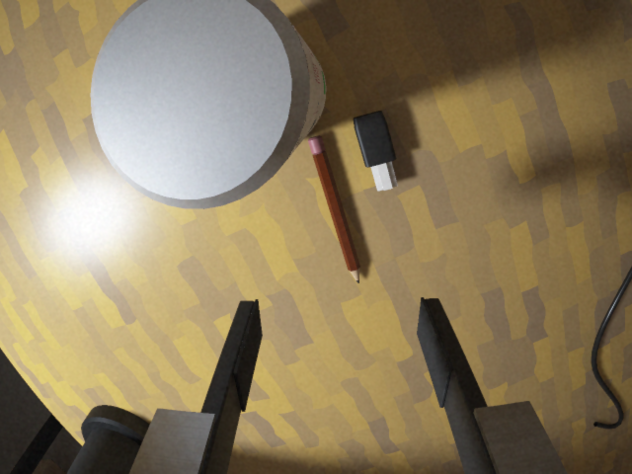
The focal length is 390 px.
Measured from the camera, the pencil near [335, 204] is 22.1 centimeters away.
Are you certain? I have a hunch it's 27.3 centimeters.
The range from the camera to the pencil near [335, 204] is 22.1 centimeters.
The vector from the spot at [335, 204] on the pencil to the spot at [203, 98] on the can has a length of 13.4 centimeters.
